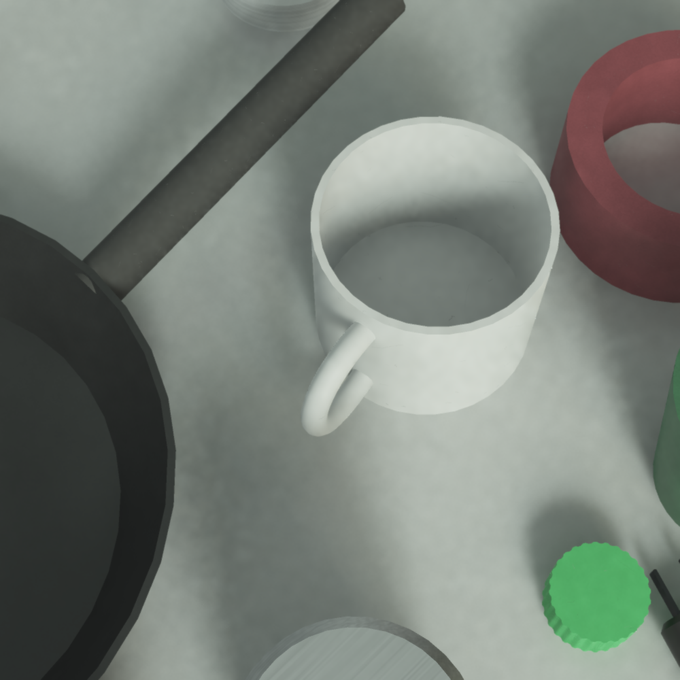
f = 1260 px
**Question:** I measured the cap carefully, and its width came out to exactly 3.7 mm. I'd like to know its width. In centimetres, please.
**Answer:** I think there's been a mix-up: it looks like 3.7 cm, not 3.7 mm.

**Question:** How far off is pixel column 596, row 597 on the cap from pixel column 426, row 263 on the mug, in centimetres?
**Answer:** That's roughly 15.8 cm.

